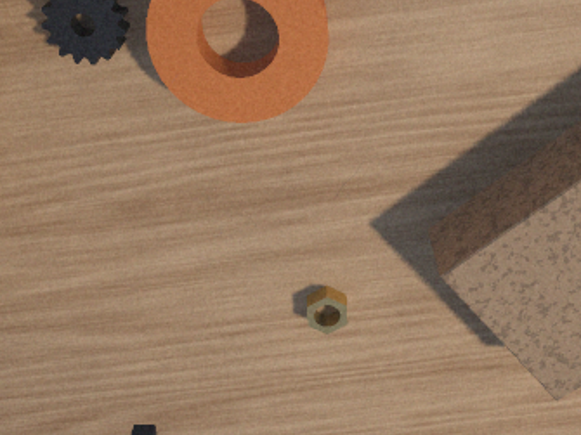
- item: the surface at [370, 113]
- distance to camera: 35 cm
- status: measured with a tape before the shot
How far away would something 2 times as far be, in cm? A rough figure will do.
70 cm.

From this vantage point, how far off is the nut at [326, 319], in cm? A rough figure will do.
~40 cm.

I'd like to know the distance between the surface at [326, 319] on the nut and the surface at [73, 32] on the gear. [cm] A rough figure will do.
~18 cm.

